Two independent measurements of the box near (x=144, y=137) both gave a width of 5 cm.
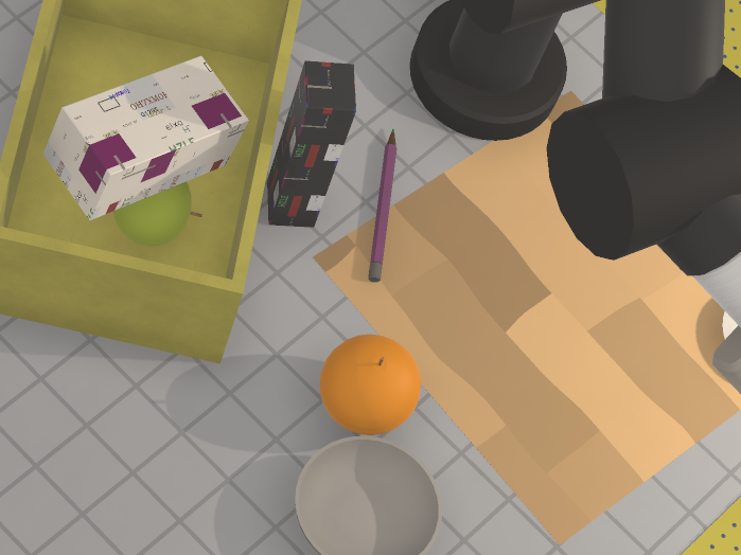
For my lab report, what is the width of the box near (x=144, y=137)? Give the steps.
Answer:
Real span = 5.0 cm (your figure)
So the width is 5.0 cm.
